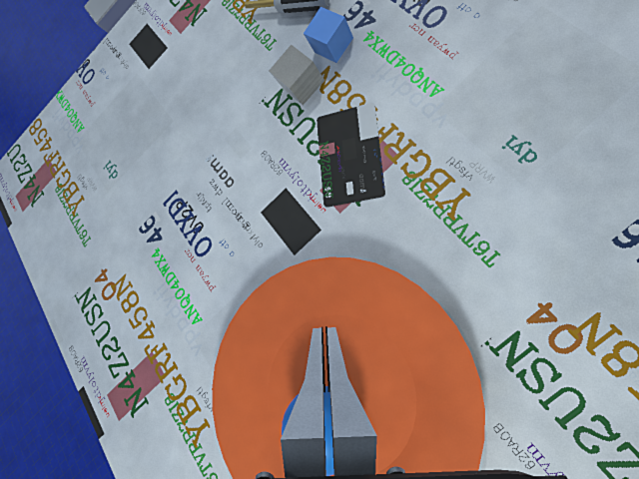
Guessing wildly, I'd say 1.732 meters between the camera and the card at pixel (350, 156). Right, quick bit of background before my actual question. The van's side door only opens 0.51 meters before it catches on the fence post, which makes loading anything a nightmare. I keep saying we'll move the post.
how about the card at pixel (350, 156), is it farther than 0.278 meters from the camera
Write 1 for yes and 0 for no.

1

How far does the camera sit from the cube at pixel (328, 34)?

0.333 meters

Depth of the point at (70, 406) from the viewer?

1.433 meters

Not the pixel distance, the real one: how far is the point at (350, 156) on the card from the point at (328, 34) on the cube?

0.106 meters

